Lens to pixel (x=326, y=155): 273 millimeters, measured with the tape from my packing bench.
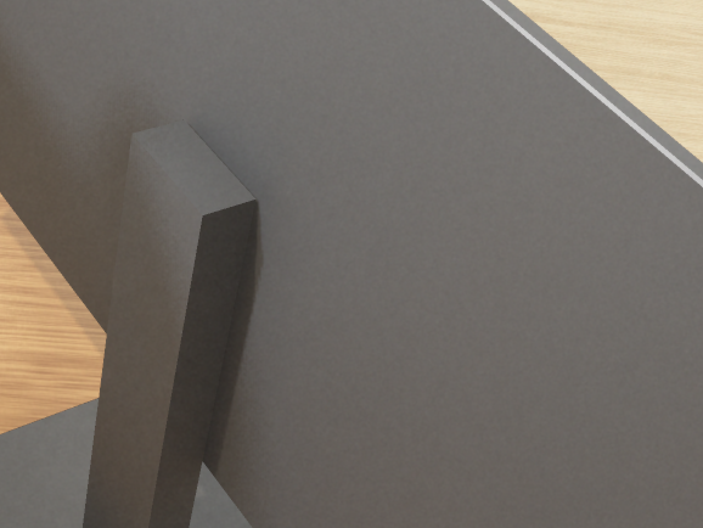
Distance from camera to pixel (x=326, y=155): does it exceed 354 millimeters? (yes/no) no
